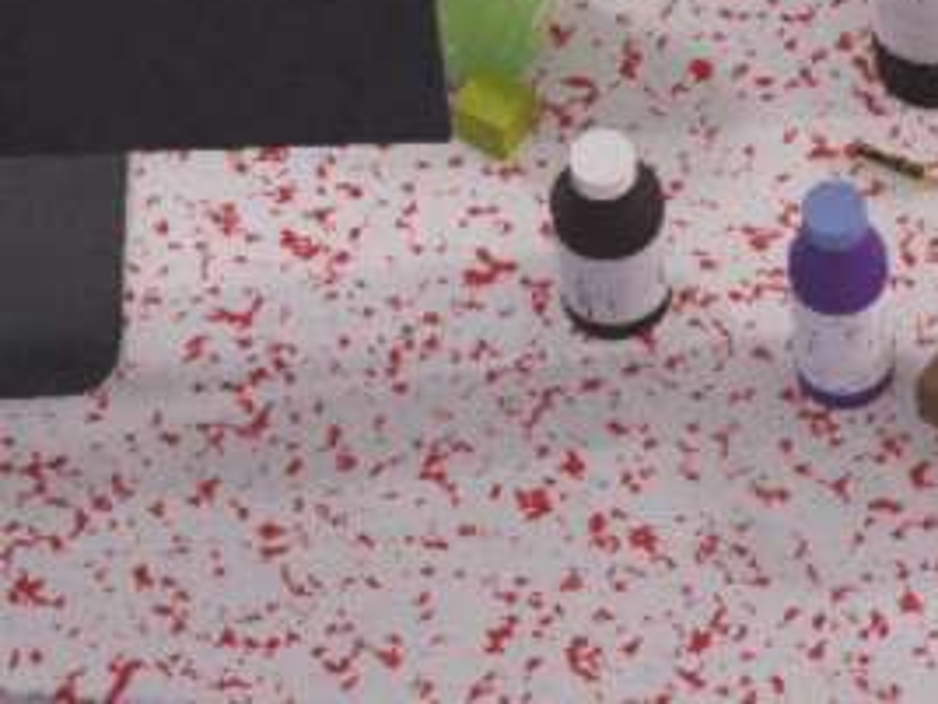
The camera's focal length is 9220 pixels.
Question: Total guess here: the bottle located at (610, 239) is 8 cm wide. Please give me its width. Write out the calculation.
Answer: Depth ≈ 427.6 cm
Opposite edges: (553, 241), (668, 228)
Span in the image = sqrt((668 - 553)^2 + (241 - 228)^2) = 116 px
True span = depth * span in the image / focal length = 427.6 * 116 / 9220 = 5.4 cm
